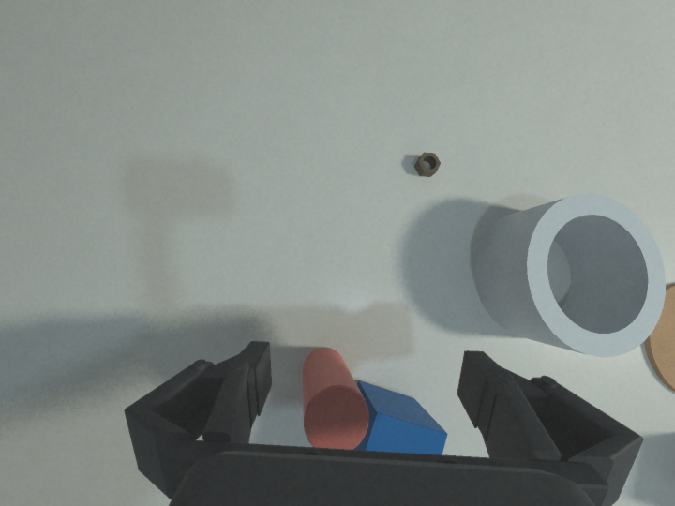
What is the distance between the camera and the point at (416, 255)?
195 mm.

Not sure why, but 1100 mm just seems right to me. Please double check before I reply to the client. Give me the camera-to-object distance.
195 mm.

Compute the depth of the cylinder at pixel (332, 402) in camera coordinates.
113 mm.

